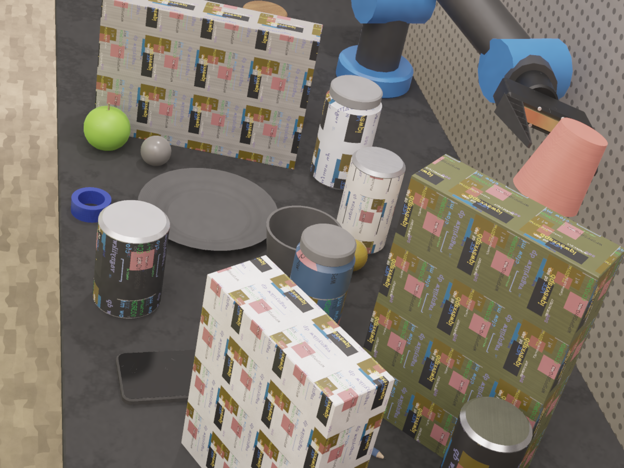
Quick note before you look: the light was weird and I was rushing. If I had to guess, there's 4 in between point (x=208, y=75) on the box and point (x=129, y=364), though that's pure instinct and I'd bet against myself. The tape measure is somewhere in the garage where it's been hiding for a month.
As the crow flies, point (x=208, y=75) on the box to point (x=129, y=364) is 18 in.
